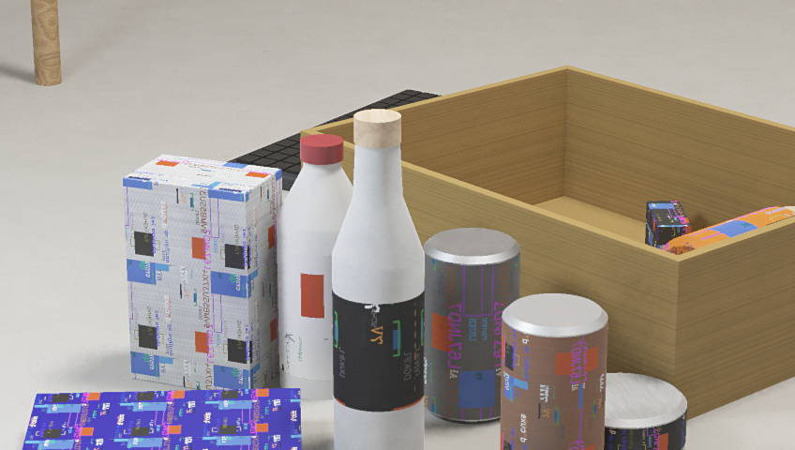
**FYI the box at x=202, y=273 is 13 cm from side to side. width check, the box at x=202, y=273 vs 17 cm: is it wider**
No.

